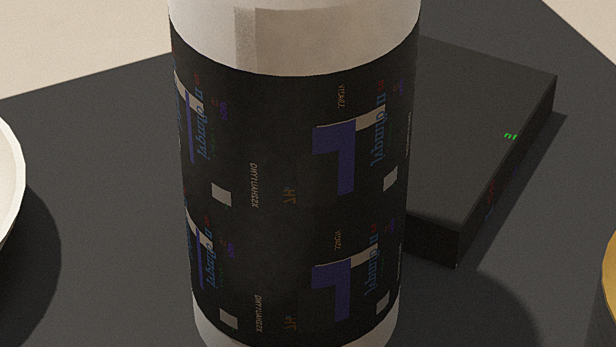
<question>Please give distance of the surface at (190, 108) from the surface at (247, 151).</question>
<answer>0.8 inches</answer>
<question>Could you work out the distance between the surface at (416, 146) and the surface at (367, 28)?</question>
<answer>5.8 inches</answer>
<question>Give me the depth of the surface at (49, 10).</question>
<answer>68.3 inches</answer>
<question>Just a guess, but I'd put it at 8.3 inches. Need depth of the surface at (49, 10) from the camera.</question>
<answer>68.3 inches</answer>
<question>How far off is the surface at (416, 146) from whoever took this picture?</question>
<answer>18.1 inches</answer>
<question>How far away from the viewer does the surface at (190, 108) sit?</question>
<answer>13.6 inches</answer>
